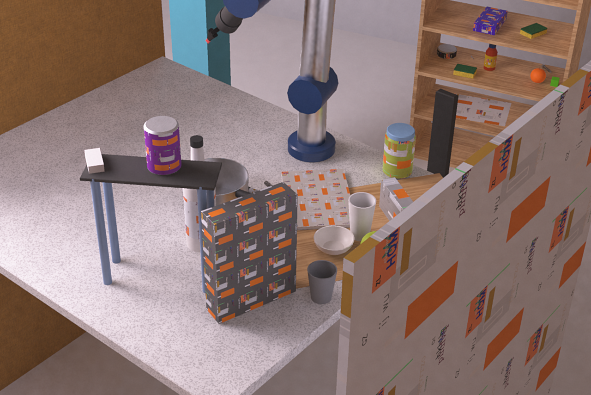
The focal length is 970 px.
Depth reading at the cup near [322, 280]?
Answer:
2.15 m
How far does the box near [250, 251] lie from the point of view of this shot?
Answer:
2.08 m
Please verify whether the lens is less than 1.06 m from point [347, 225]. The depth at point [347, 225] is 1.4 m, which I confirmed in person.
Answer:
No
